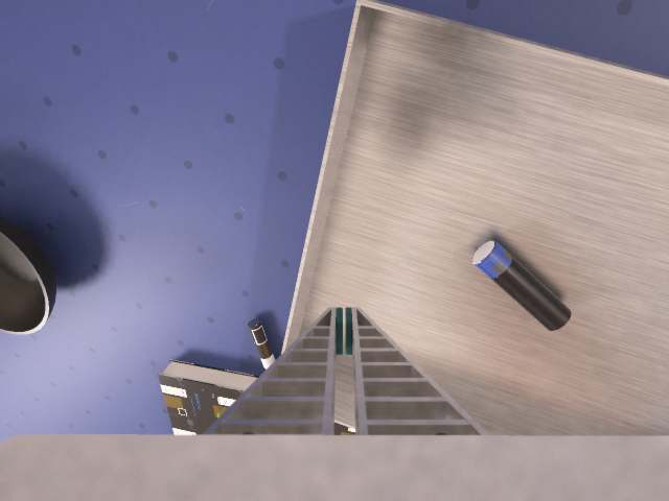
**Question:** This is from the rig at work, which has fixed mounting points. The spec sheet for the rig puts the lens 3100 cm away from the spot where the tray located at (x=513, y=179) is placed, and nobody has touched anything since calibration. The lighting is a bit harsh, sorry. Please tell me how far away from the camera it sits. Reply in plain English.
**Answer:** It looks closer to 23.7 cm, so I'd double-check that 3100 cm.

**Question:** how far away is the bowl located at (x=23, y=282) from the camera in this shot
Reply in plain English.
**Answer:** Somewhere near 37.8 cm.

